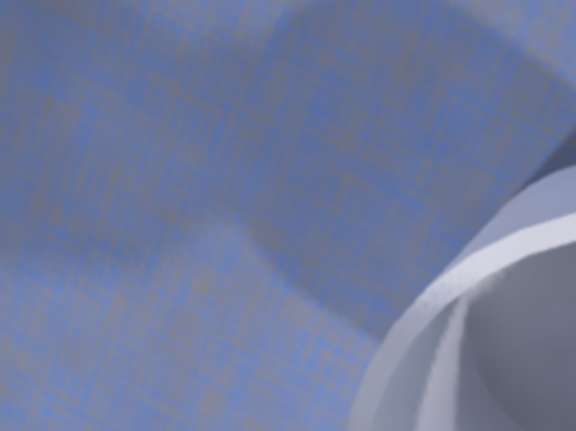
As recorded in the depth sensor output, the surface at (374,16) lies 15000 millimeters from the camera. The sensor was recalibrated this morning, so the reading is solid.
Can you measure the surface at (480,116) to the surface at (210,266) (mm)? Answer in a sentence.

That's roughly 78 millimeters.

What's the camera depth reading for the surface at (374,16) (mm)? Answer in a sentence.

It looks closer to 189 millimeters, so I'd double-check that 15000 millimeters.

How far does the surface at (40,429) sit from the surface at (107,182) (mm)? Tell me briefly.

Roughly 76 millimeters.

